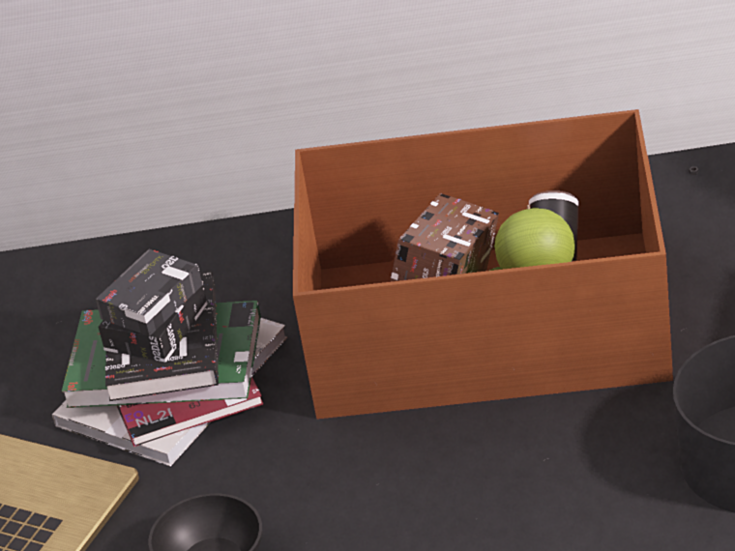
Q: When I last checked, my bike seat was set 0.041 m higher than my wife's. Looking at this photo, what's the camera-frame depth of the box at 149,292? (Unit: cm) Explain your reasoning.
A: True size ≈ 10.1 cm
Opposite edges: (116, 324), (182, 260)
Size in the image = √((182 - 116)² + (324 - 260)²) = 92 px
Focal length ≈ 2300 px
Distance = focal length × true size / size in the image = 2300 × 10.1 / 92 = 252.5 cm
